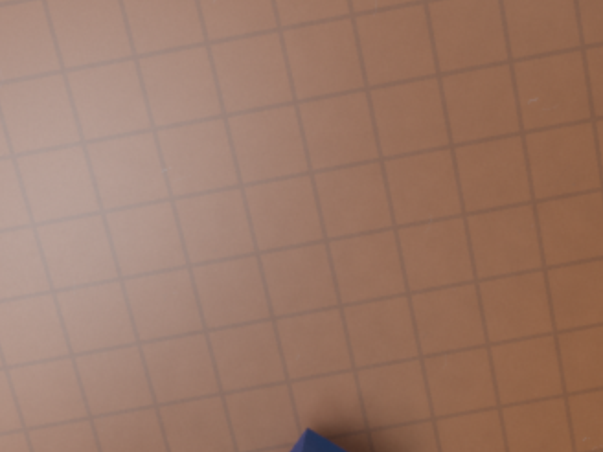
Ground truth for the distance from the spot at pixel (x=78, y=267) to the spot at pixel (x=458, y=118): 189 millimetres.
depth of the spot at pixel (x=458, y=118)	445 millimetres
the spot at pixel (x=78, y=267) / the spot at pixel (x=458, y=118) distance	189 millimetres
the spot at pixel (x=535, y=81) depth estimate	437 millimetres
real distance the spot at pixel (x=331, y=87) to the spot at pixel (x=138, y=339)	151 millimetres
